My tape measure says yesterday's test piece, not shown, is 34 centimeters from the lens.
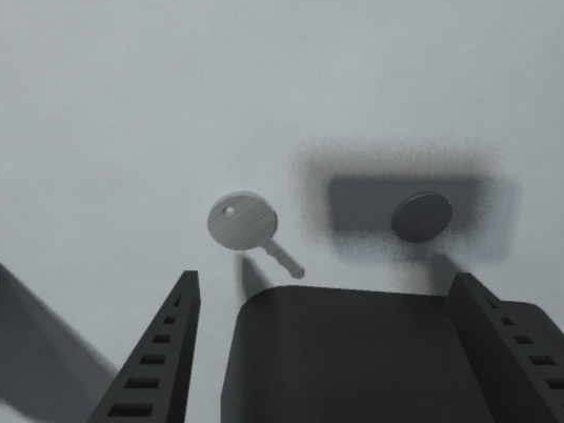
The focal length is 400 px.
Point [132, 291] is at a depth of 15.6 centimeters.
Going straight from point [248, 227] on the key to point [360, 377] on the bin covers 6.2 centimeters.
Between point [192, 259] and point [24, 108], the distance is 7.4 centimeters.
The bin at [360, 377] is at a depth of 13.4 centimeters.
